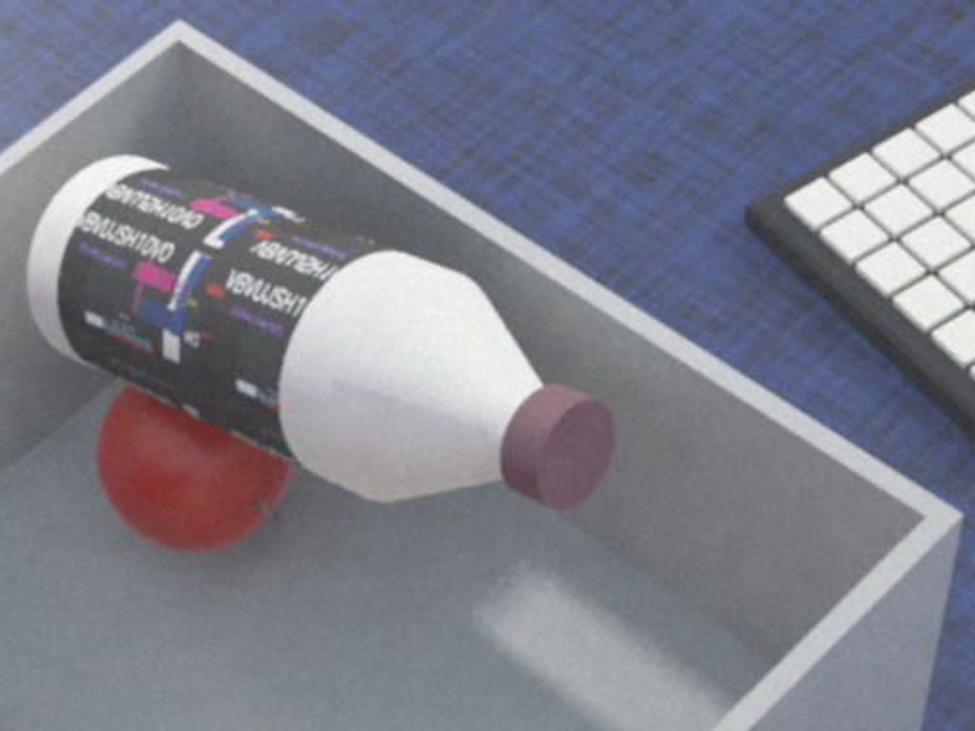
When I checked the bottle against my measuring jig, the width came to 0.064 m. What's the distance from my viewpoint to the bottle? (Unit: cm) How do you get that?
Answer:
Actual size = 6.4 cm (from the question)
Endpoints: (281, 458), (363, 238)
Size in the image = √((363 - 281)² + (458 - 238)²) = 235 px
Focal length ≈ 2220 px
Depth = focal length · actual size / size in the image = 2220 · 6.4 / 235 = 60.5 cm
